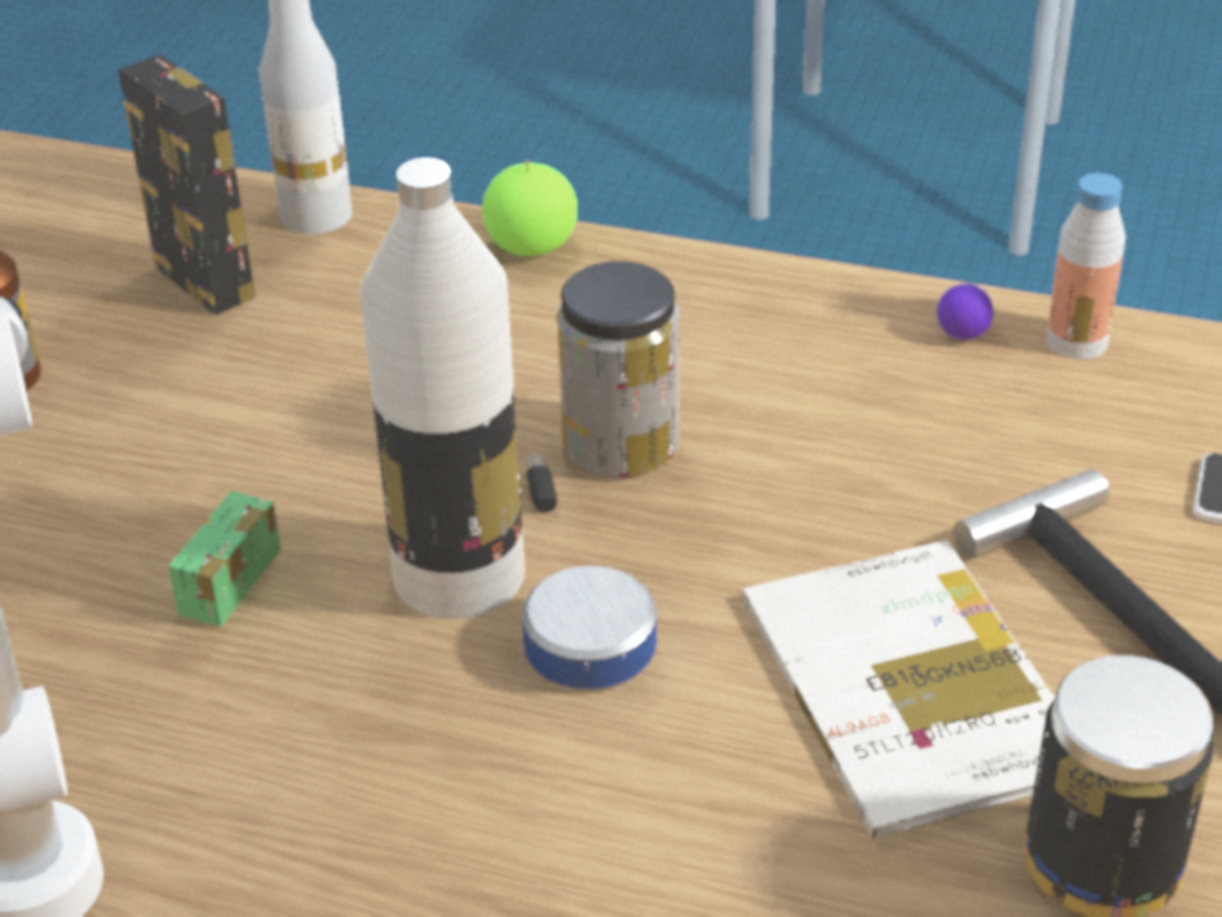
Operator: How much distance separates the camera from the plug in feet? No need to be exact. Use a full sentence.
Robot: The plug is at a depth of 5 ft.
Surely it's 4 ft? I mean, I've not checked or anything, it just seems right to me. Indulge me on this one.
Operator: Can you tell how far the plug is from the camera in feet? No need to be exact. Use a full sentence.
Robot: Relative to the camera, the plug sits at a depth of 5 ft.
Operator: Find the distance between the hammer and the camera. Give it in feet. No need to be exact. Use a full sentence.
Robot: The camera sees the hammer at a depth of 4 ft.
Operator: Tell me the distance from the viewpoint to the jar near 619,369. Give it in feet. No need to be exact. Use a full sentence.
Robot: The distance from the camera to the jar near 619,369 is 5 ft.
